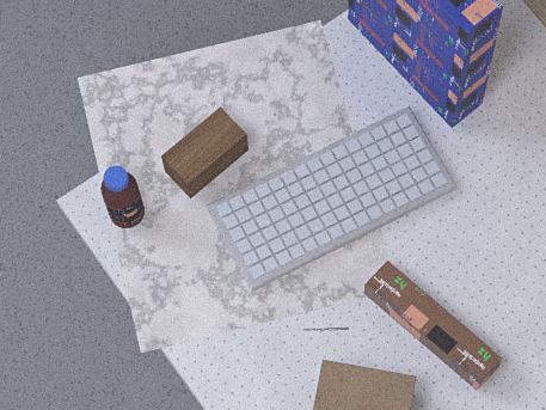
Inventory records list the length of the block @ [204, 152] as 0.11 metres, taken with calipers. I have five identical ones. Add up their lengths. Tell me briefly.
Going by the figure you gave, it's 0.55 metres.
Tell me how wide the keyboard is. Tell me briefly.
The span of the keyboard from edge to edge is 0.13 metres.
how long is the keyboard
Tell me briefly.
The overall length of the keyboard works out to 0.3 metres.
